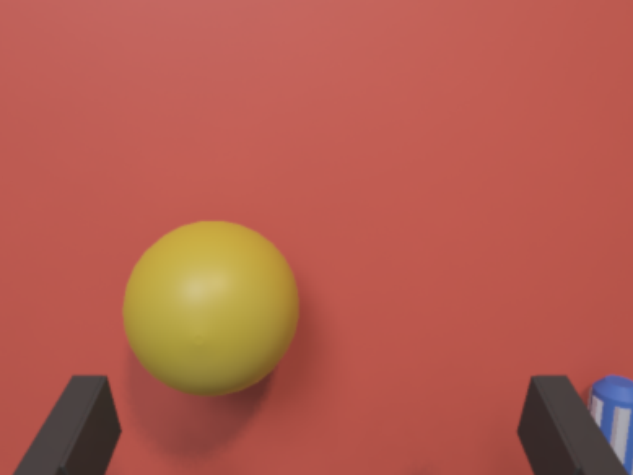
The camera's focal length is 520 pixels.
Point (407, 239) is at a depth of 15.2 cm.
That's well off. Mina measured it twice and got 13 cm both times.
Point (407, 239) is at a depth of 13 cm.
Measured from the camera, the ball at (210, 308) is 9.4 cm away.
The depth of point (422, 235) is 13 cm.
